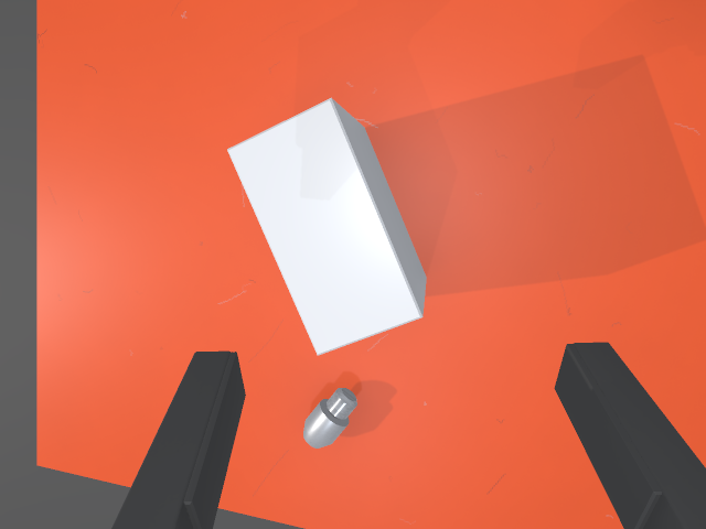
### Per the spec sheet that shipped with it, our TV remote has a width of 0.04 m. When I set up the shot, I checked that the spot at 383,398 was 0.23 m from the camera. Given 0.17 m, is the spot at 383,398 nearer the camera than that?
no

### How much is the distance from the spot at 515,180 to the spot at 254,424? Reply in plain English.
I get 0.18 m.

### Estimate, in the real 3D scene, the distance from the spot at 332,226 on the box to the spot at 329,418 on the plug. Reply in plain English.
I get 0.11 m.

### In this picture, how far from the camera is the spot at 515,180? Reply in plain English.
0.2 m.

